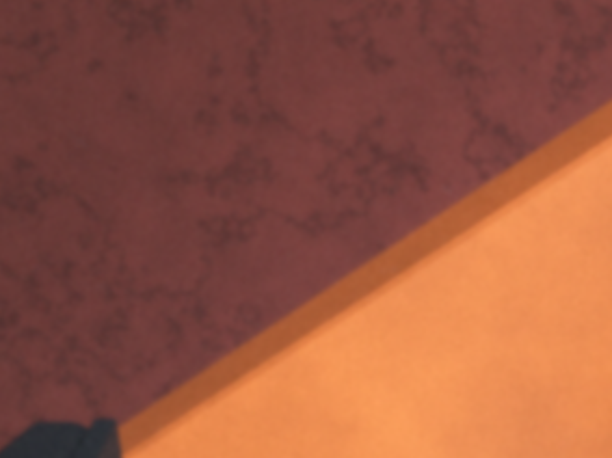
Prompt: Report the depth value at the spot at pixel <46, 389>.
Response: 143.5 centimeters

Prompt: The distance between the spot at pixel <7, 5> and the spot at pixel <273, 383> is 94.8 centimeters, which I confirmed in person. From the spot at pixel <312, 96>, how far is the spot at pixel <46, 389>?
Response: 56.8 centimeters

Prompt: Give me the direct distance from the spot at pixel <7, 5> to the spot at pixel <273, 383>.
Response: 94.8 centimeters

